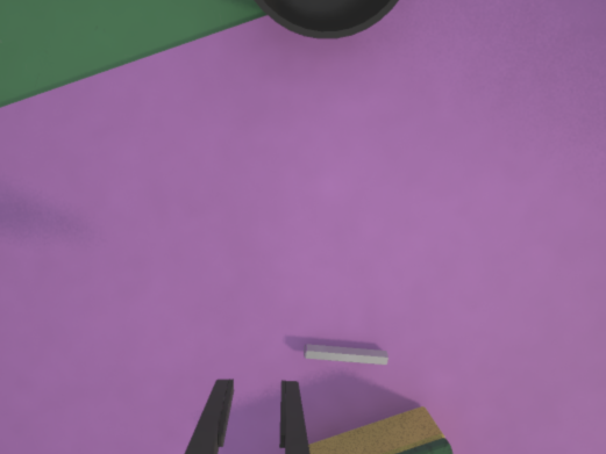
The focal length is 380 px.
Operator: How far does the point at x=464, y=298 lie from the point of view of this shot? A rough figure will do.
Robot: 9 in.
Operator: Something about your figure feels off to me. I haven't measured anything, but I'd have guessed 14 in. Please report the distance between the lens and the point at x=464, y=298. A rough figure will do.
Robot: 9 in.
